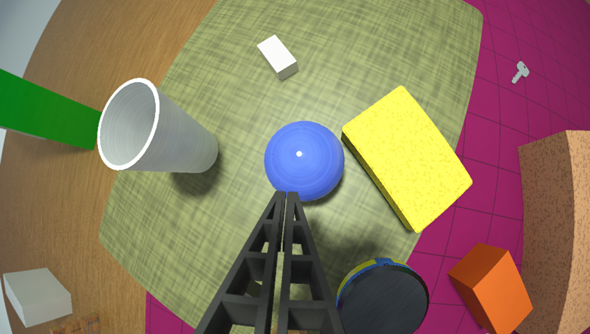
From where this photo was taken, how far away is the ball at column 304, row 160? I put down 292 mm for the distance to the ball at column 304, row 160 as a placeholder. 169 mm or so.
